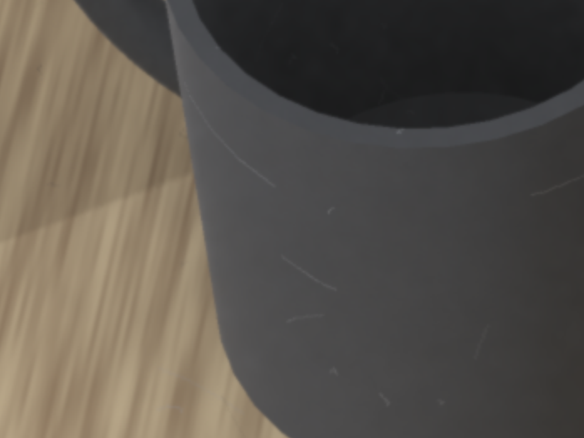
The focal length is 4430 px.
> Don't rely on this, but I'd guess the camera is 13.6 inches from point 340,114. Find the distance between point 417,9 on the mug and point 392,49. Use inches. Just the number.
0.4
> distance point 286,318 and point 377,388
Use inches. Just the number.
0.6
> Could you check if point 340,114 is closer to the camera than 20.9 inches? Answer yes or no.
no
